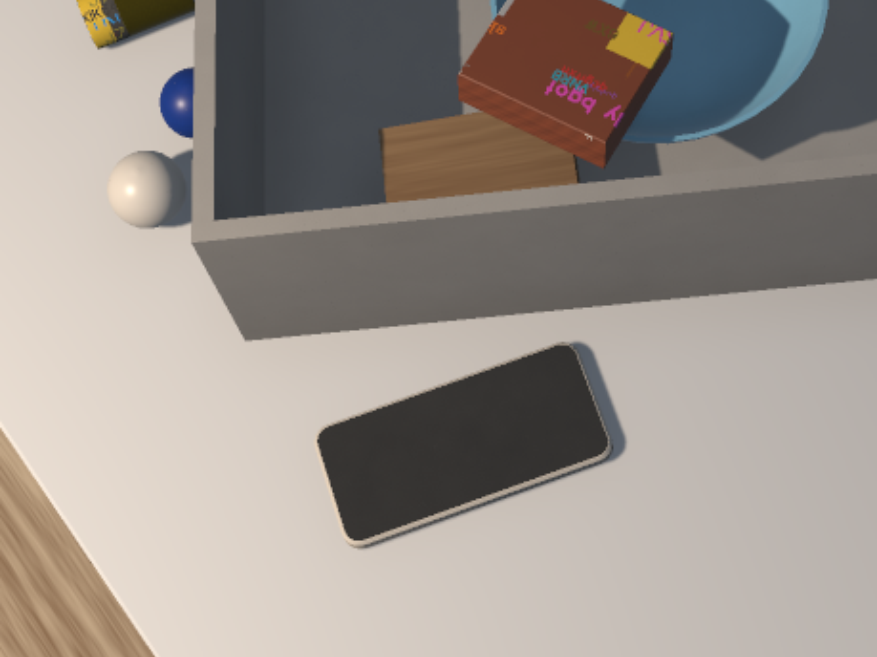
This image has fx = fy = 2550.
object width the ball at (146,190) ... 4 centimetres.
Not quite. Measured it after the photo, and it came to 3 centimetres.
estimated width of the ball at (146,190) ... 3 centimetres.
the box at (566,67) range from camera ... 96 centimetres.
